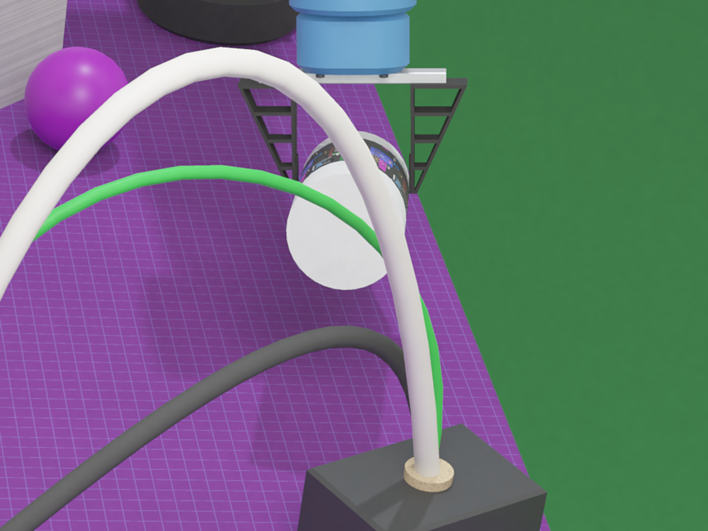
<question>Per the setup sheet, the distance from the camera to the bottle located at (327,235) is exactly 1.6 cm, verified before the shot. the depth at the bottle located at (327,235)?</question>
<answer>Roughly 1.63 meters. The 1.6 cm figure must have the wrong number or unit.</answer>
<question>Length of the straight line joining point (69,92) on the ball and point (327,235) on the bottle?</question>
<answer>Approximately 0.3 meters</answer>
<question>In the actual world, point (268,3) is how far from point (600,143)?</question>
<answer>Approximately 2.06 meters</answer>
